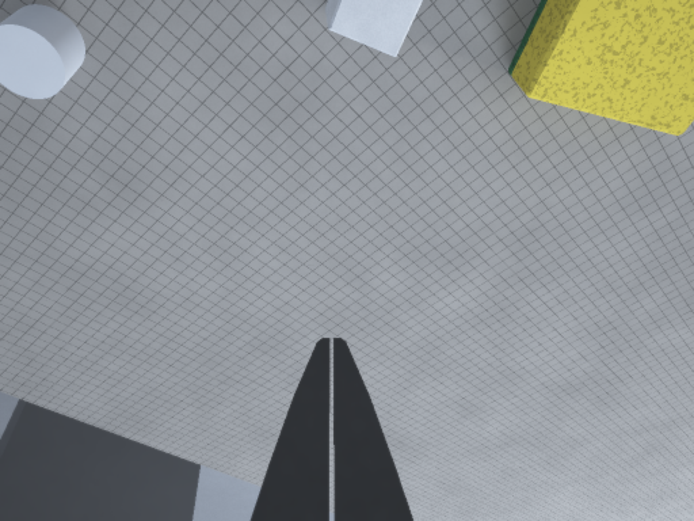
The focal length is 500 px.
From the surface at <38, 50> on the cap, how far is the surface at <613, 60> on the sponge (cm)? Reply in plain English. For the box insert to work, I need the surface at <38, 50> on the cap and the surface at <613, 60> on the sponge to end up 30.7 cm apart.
That's roughly 27.7cm.

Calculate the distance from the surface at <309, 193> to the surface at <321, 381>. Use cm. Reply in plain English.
About 22.2cm apart.

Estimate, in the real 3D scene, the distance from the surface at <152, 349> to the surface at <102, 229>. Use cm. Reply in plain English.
That's roughly 12.9cm.

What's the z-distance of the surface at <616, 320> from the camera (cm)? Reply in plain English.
44.7cm or so.

